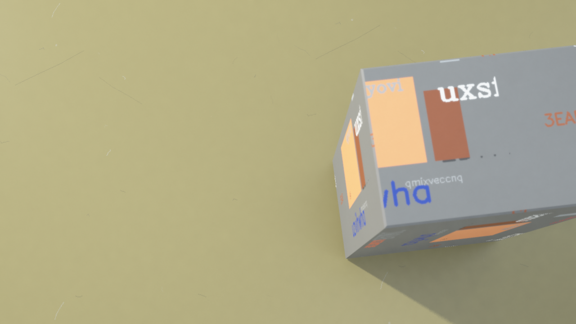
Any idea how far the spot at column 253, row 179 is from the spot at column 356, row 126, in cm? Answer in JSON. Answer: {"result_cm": 13.3}
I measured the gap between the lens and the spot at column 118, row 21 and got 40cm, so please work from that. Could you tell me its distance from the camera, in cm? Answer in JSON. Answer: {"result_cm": 40}
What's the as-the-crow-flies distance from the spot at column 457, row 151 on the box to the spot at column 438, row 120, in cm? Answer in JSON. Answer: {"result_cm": 1.3}
